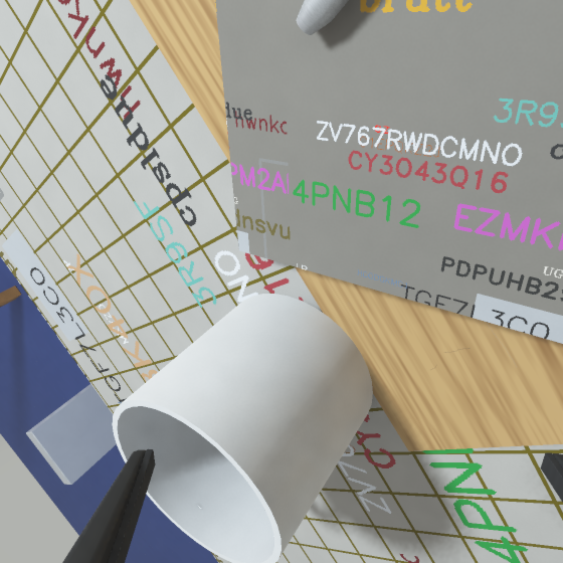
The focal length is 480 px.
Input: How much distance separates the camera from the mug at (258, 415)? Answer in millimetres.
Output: 178
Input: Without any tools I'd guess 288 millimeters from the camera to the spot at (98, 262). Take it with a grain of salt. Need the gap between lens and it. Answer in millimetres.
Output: 314
